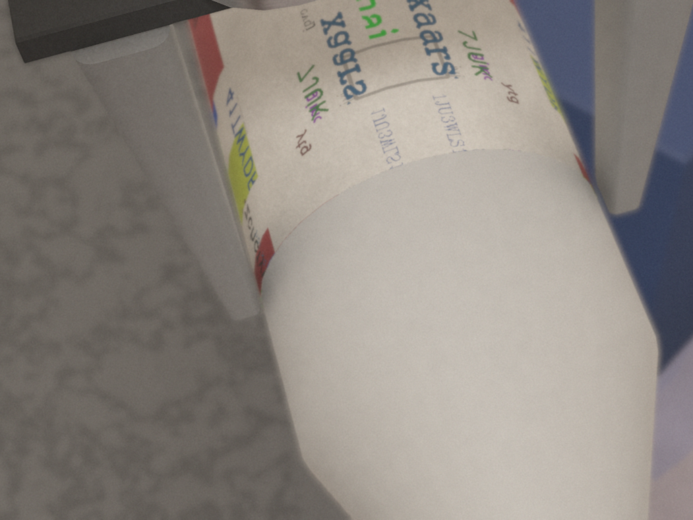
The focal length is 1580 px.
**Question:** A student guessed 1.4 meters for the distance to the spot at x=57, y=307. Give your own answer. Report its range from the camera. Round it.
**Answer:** 1.9 meters

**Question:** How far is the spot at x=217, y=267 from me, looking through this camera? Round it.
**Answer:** 0.31 meters

